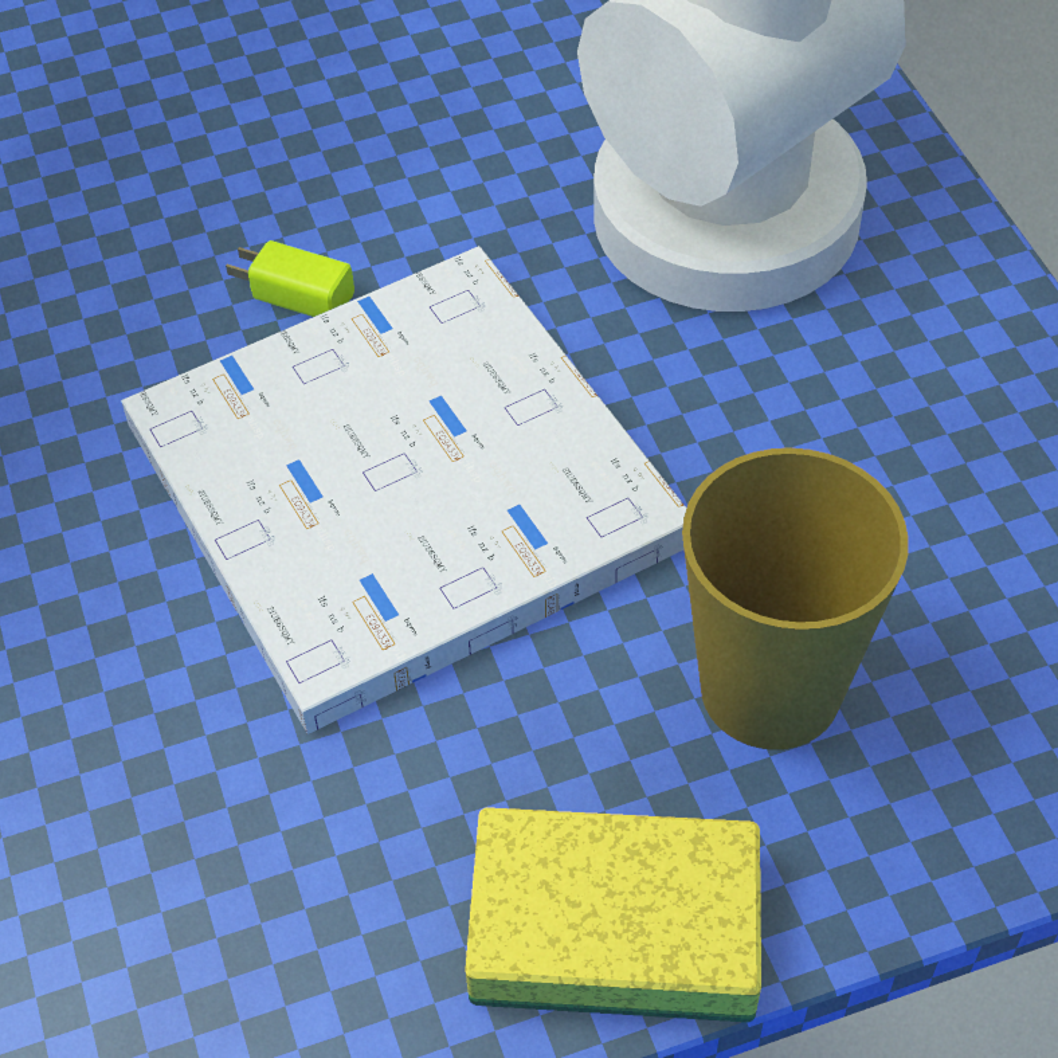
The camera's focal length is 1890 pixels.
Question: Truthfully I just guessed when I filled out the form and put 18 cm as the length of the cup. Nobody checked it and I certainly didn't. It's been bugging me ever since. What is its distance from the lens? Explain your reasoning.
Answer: Physical span ≈ 12.3 cm
Edge pixels: (711, 718), (834, 455)
Apparent span = √((834 - 711)² + (718 - 455)²) = 290 px
Distance = focal length × physical span / apparent span = 1890 × 12.3 / 290 = 80.2 cm
